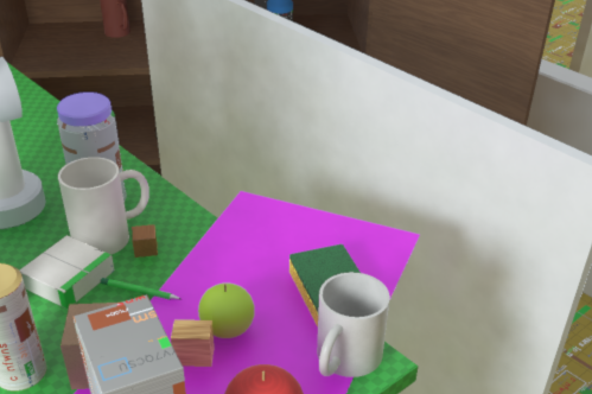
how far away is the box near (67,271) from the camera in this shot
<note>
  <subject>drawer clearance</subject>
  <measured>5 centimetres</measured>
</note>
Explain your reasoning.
Physical size ≈ 8.9 cm
Edge pixels: (37, 294), (96, 248)
Apparent size = √((96 - 37)² + (294 - 248)²) = 75 px
Focal length ≈ 770 px
Distance from the camera = focal length · physical size / apparent size = 770 · 8.9 / 75 = 91.4 cm
